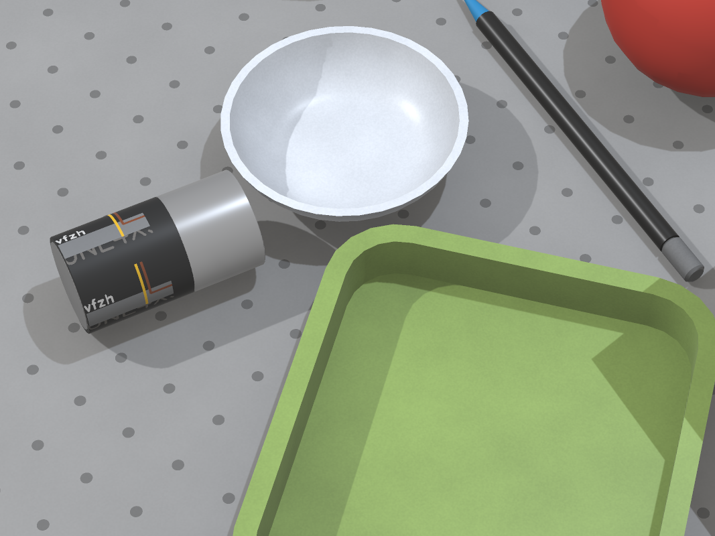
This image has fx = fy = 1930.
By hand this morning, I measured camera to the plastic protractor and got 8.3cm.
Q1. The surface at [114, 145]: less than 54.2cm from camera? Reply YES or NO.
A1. NO.

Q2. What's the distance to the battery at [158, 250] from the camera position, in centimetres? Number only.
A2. 60.2

